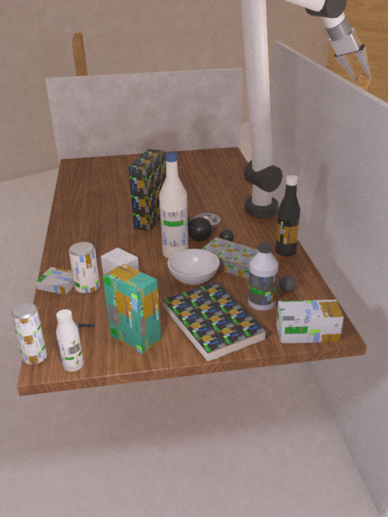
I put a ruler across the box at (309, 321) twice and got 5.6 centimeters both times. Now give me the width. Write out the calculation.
Real span = 5.6 cm (given)
So the width is 5.6 cm.
